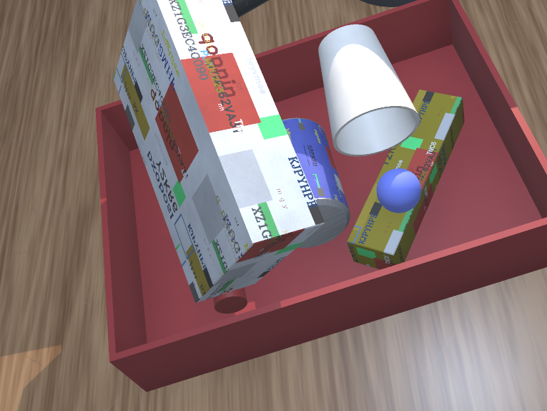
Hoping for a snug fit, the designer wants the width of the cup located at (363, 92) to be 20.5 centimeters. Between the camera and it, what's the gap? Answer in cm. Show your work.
Actual size ≈ 6.9 cm
Endpoints: (327, 106), (395, 72)
Apparent size = sqrt((395 - 327)^2 + (106 - 72)^2) = 76 px
Focal length ≈ 710 px
Depth = focal length * actual size / apparent size = 710 * 6.9 / 76 = 64.5 cm
